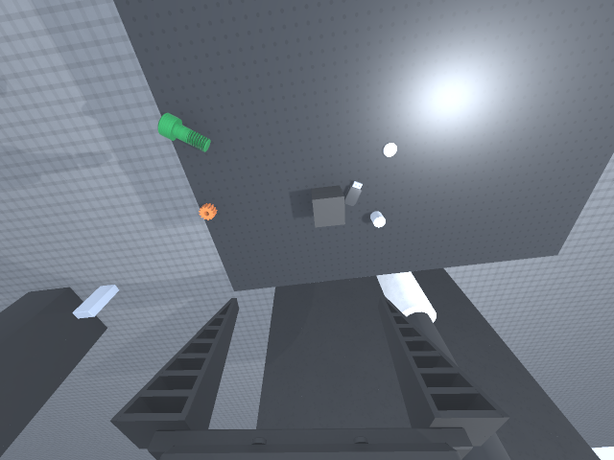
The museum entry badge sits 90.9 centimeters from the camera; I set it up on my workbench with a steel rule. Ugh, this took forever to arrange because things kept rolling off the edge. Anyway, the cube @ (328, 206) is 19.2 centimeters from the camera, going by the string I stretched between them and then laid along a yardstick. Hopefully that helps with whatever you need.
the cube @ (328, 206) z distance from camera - 19.2 centimeters
